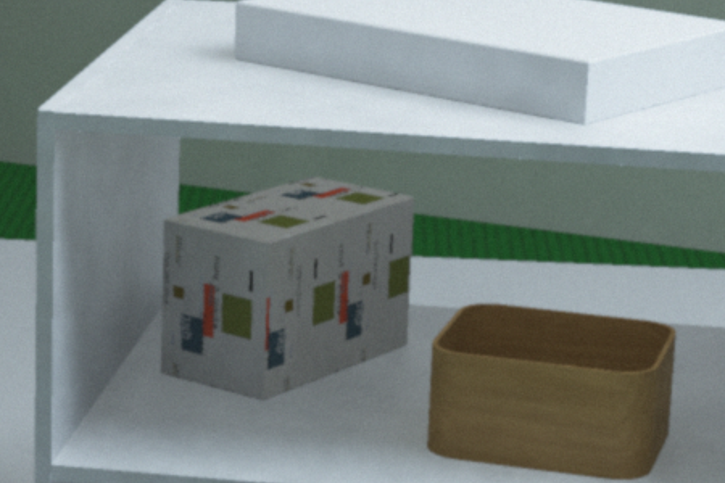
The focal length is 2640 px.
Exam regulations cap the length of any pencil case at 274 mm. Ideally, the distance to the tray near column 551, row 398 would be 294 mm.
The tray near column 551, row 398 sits 1149 mm from the camera.
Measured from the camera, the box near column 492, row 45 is 1132 mm away.
